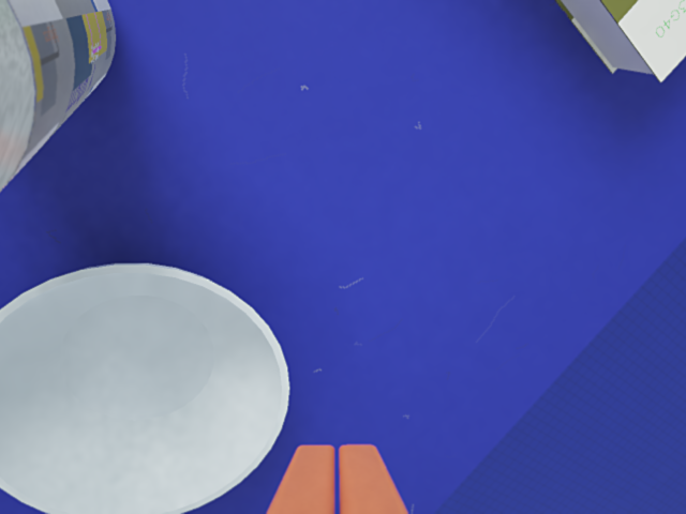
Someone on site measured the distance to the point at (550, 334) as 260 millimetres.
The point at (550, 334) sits 260 millimetres from the camera.
